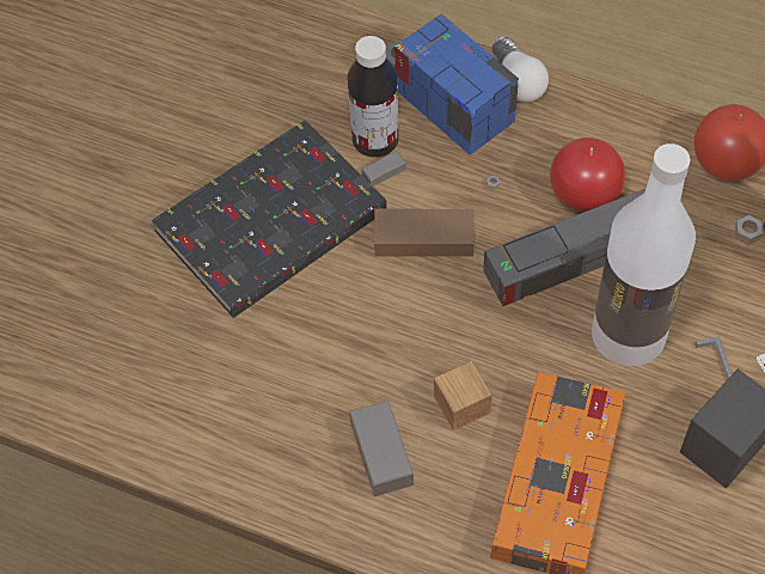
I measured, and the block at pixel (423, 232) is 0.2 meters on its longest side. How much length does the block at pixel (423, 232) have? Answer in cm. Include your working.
Real size = 20.0 cm (as stated)
No estimate is needed, so the answer is 20.0 cm.
